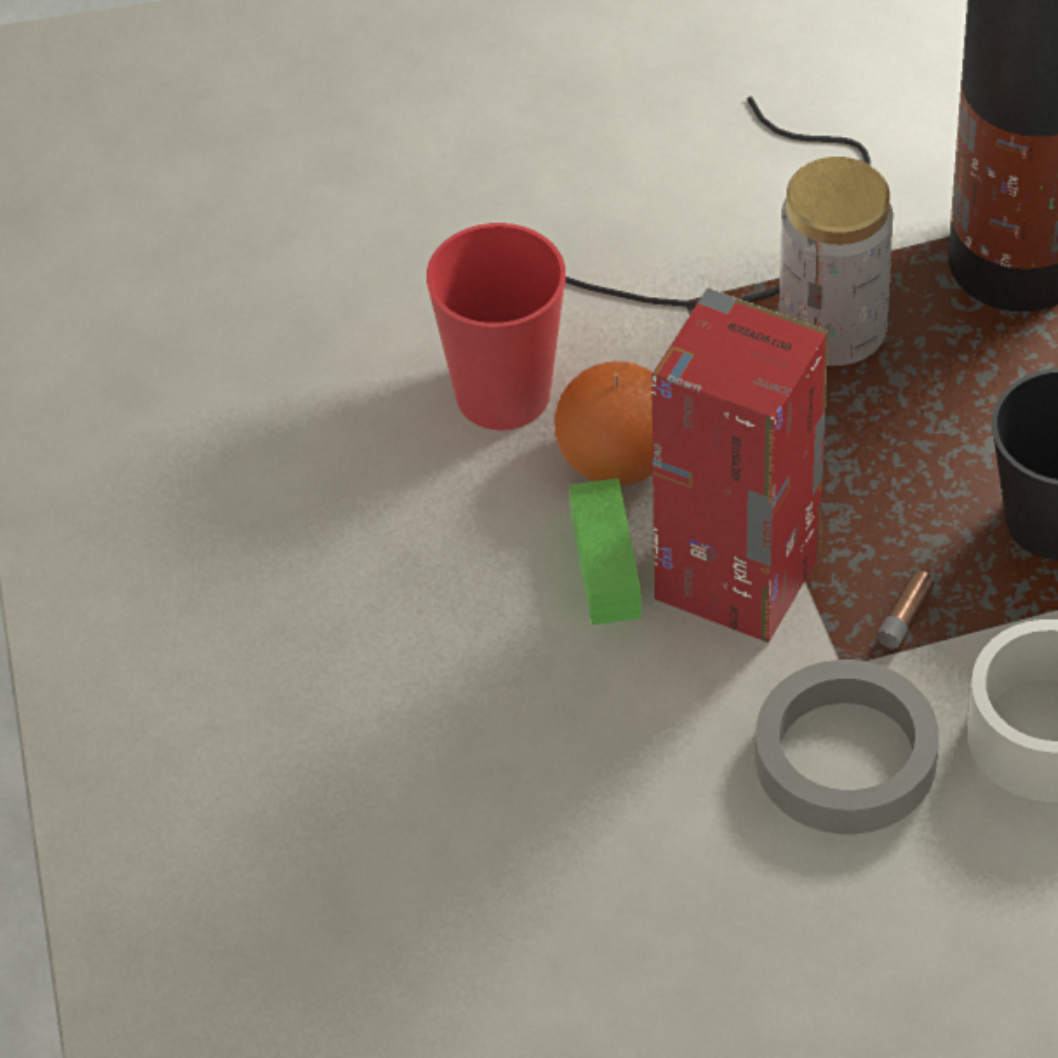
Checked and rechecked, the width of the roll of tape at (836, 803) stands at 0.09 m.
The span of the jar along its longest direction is 0.12 m.
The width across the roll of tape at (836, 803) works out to 0.09 m.
